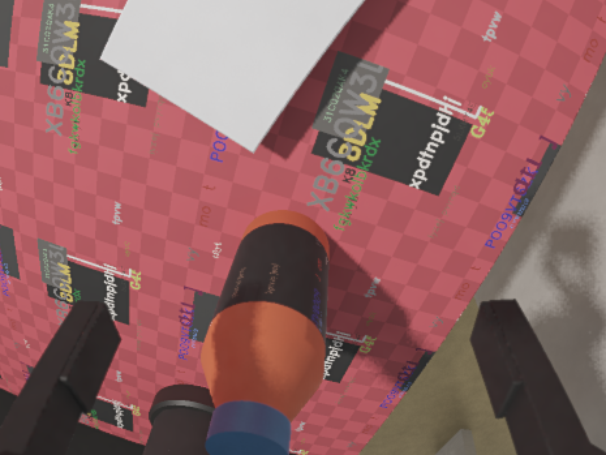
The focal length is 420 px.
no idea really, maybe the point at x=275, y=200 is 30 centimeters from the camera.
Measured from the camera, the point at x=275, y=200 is 23.1 centimeters away.
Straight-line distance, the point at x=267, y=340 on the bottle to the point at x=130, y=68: 13.6 centimeters.
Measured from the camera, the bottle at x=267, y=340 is 15 centimeters away.
